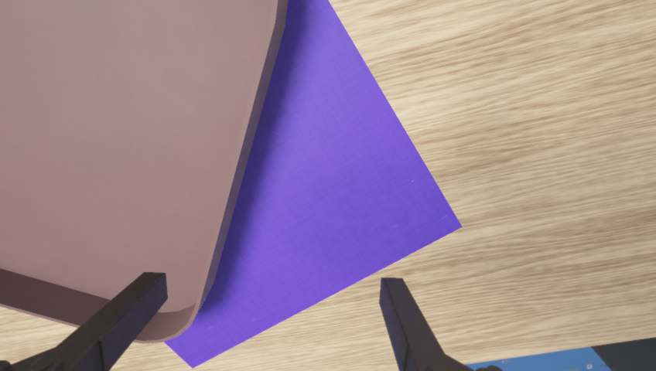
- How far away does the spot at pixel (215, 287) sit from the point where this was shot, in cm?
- 28.5cm or so.
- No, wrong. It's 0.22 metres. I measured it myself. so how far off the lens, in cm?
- It's 22cm away.
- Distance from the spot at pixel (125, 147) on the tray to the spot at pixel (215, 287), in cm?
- I get 10.3cm.
